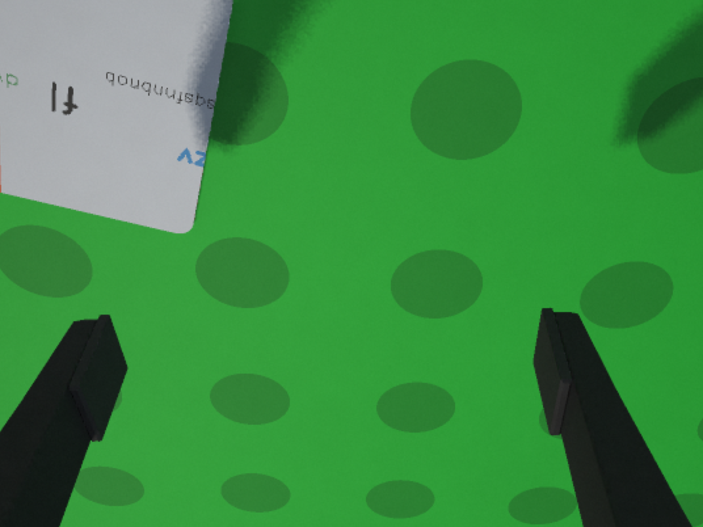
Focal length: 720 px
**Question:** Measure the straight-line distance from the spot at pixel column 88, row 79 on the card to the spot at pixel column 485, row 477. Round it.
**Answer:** Close to 0.15 m.

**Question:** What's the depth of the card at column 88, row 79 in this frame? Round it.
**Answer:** Looks like 0.13 m.

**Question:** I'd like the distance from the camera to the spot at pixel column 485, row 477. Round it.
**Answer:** Approximately 0.2 m.

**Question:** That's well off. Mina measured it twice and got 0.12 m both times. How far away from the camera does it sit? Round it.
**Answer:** No need to estimate: it's 0.12 m.

